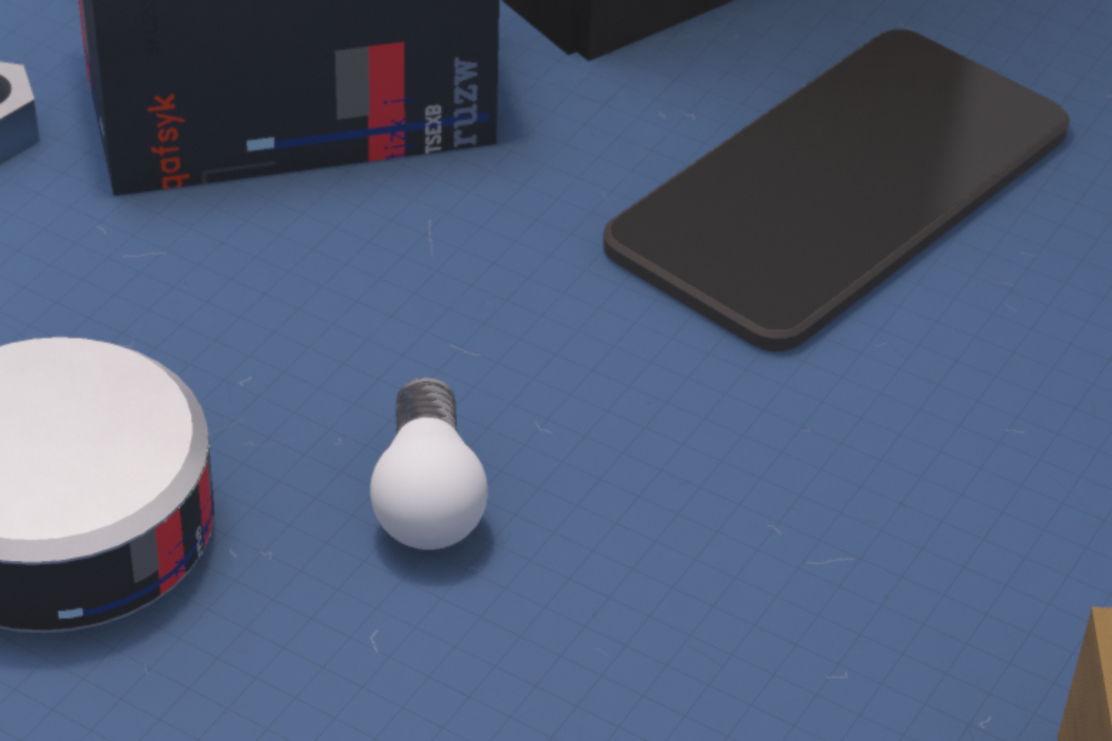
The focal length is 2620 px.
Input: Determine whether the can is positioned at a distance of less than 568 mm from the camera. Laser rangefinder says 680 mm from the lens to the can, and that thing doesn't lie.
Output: Nope
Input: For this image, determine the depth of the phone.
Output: 810 mm
